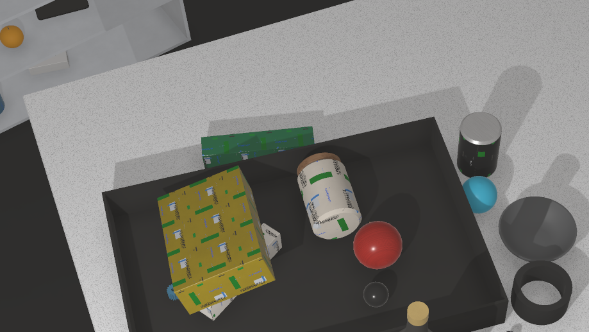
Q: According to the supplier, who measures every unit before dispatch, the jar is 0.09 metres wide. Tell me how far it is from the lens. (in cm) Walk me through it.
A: True span ≈ 9.0 cm (given)
Edge pixels: (304, 203), (351, 188)
Span in pixels = √((351 - 304)² + (203 - 188)²) = 49 px
Focal length ≈ 1120 px
Depth = focal length · true span / span in pixels = 1120 · 9.0 / 49 = 205.7 cm
